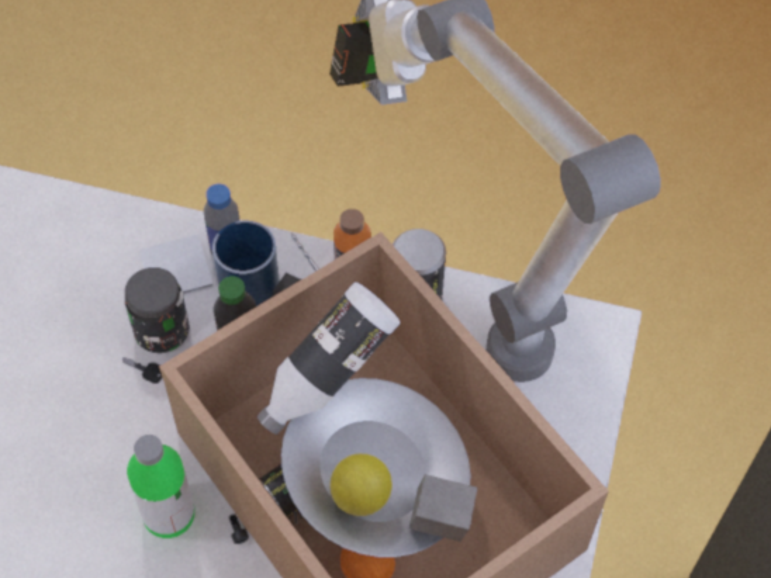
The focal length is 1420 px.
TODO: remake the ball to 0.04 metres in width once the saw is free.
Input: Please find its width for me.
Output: About 0.06 metres
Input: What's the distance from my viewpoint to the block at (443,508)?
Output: About 1.49 metres
